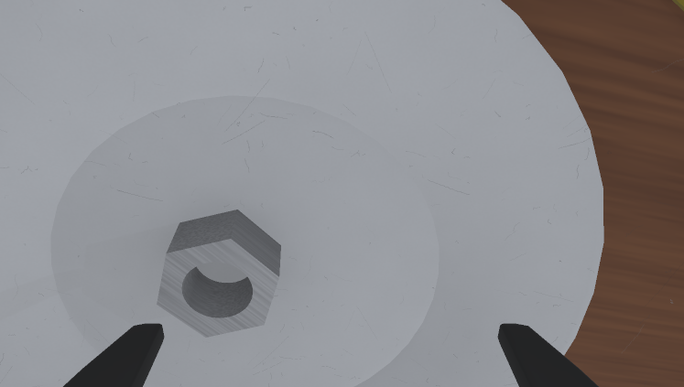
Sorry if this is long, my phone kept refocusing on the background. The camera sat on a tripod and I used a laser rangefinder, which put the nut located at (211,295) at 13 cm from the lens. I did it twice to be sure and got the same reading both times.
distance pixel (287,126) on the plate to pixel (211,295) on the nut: 5.2 cm
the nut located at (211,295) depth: 13 cm
